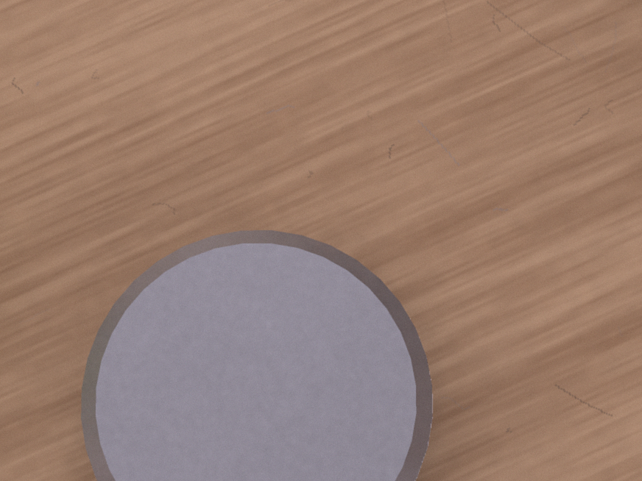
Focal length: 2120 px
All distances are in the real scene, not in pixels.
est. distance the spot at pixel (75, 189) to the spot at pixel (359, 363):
10 centimeters
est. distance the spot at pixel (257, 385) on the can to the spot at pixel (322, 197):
7 centimeters
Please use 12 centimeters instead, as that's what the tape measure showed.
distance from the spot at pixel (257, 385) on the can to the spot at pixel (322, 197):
12 centimeters
